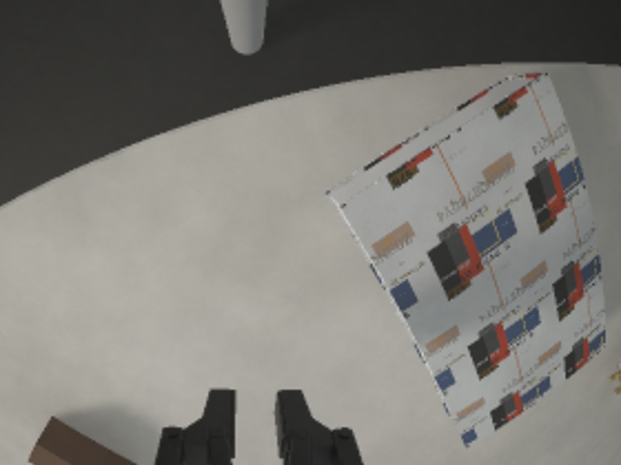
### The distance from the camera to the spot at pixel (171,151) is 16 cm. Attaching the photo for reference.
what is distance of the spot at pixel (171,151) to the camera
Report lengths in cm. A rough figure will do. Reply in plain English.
That's given as 16 cm.

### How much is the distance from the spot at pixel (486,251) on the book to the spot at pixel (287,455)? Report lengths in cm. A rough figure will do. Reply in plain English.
12 cm

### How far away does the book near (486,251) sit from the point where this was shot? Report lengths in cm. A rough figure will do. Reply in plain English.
16 cm from the camera.

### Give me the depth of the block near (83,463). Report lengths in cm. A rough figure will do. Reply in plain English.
17 cm from the camera.

